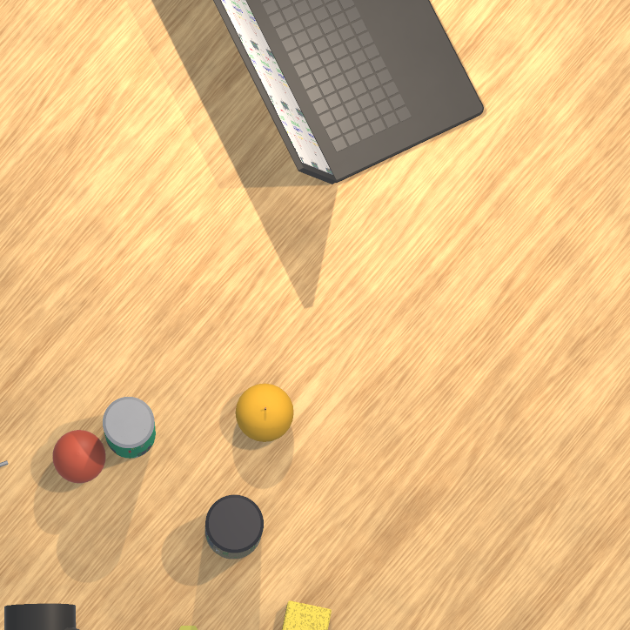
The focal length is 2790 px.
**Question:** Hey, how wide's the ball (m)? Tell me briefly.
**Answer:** 0.07 m

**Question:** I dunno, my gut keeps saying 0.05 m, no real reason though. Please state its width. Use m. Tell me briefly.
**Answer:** Probably around 0.07 m.

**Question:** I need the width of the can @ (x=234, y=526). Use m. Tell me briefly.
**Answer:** 0.07 m or so.

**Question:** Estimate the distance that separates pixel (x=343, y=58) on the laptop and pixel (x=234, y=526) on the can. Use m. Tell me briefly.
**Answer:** Roughly 0.66 m.

